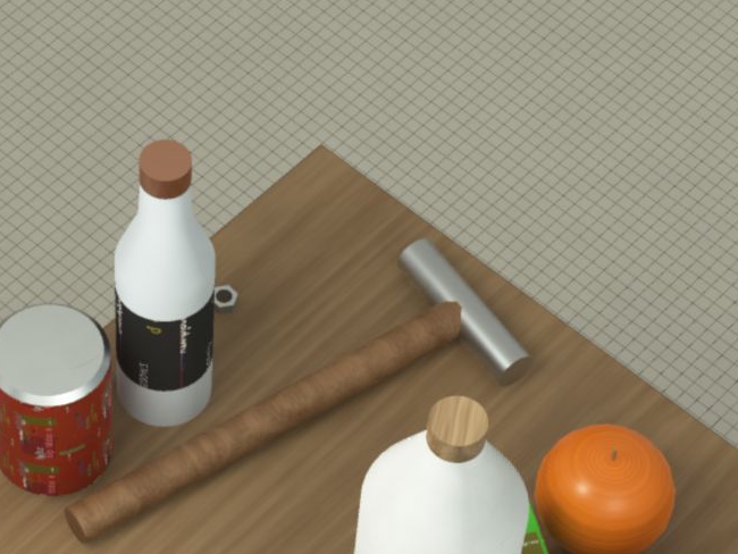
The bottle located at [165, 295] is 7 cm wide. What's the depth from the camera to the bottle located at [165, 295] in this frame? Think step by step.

Physical span = 7.0 cm (from the question)
Edge pixels: (115, 283), (214, 283)
Span in the image = 214 - 115 = 99 px
Focal length: about 2850 px
Depth = focal length * physical span / span in the image = 2850 * 7.0 / 99 = 201.5 cm
